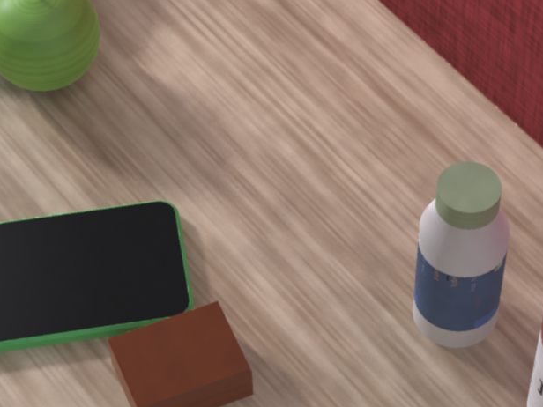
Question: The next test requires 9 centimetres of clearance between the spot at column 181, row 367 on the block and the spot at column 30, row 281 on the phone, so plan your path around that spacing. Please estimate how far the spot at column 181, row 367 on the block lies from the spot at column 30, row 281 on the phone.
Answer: I get 10.3 centimetres.

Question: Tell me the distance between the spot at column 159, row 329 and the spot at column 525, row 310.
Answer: Looks like 18.7 centimetres.

